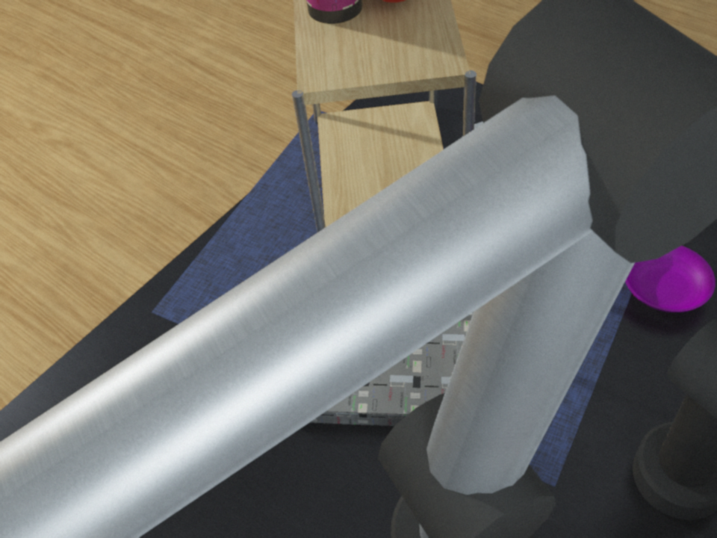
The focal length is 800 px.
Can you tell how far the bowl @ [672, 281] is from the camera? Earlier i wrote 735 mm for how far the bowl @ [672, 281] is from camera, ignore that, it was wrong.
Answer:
The bowl @ [672, 281] sits about 918 mm away.
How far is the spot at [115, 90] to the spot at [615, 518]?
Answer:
Estimated: 2447 mm.
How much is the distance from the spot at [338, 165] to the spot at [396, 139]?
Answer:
~90 mm
